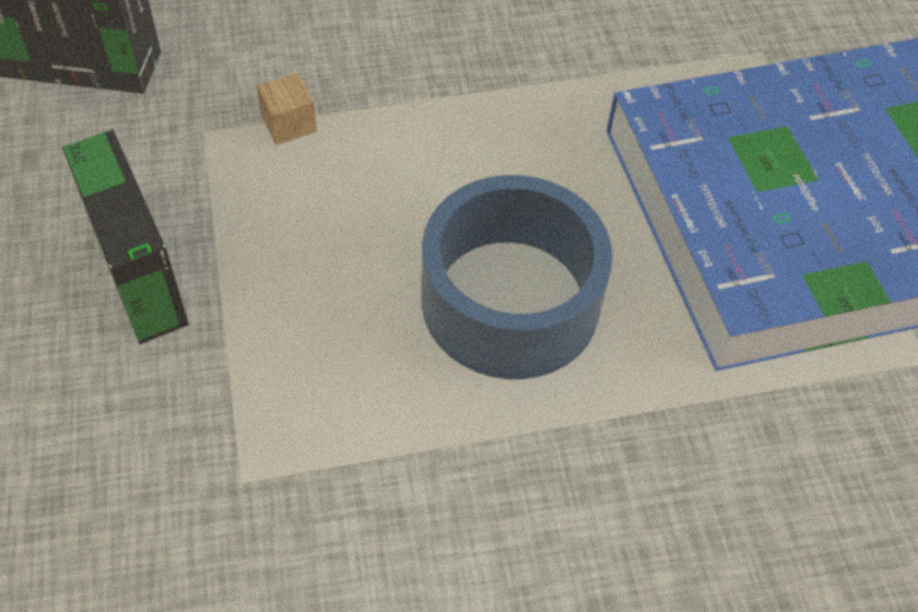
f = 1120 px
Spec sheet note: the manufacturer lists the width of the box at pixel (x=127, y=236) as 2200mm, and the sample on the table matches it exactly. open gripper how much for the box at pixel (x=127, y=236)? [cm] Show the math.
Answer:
2200mm can't be right, so I'll go by the picture.
Depth ~ 53.5 cm
Opposite edges: (99, 246), (154, 224)
Size in pixels = sqrt((154 - 99)**2 + (246 - 224)**2) = 59 px
Actual size = depth * size in pixels / focal length = 53.5 * 59 / 1120 = 2.8 cm
